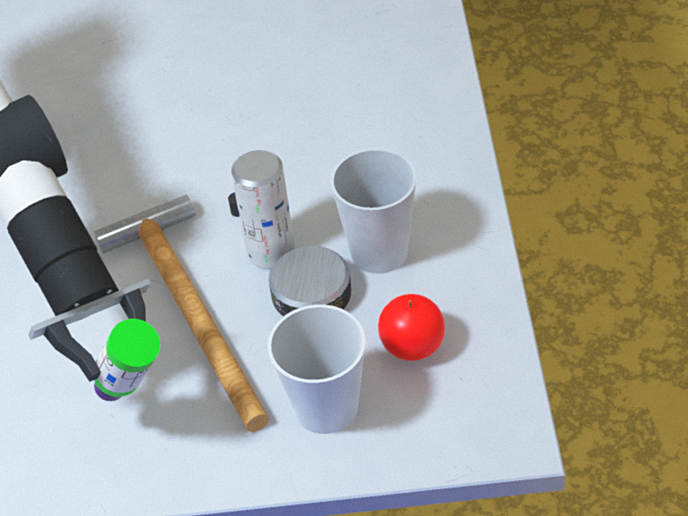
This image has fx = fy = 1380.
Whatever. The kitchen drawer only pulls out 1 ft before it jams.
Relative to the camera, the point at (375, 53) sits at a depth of 5.6 ft.
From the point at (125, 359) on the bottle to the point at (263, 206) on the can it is 0.9 ft.
